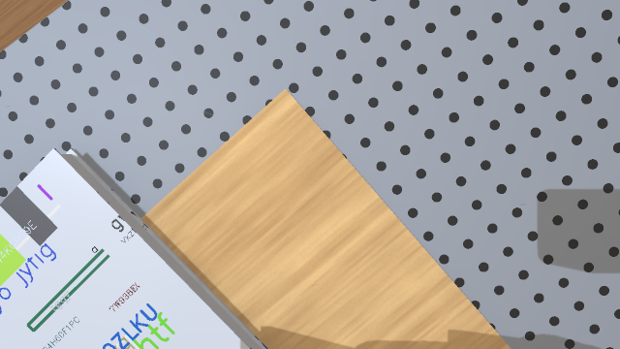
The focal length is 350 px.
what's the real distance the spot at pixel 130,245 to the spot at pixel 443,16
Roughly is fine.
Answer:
6 inches
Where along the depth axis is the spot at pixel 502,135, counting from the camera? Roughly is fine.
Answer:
6 inches
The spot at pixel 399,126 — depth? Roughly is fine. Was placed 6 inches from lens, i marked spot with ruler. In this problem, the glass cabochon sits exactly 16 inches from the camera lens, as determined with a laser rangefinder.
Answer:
6 inches
